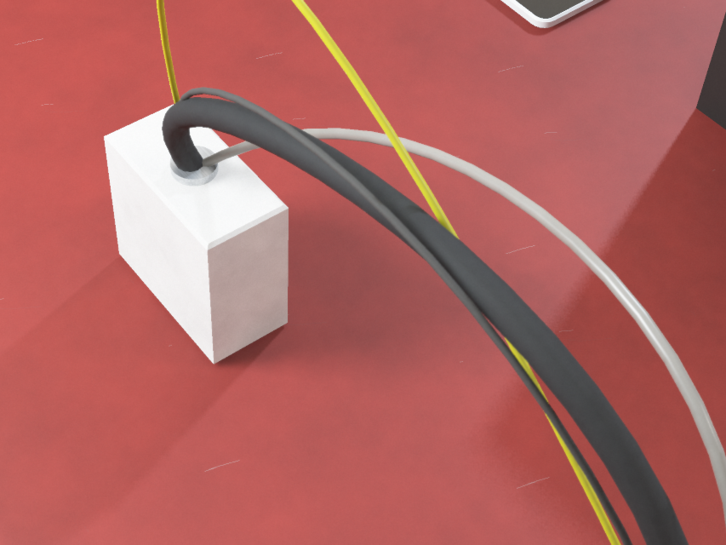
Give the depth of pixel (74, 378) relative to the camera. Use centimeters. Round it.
76 centimeters.

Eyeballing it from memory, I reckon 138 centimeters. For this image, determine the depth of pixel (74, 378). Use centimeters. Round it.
76 centimeters.

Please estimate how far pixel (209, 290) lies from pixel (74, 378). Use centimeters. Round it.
10 centimeters.

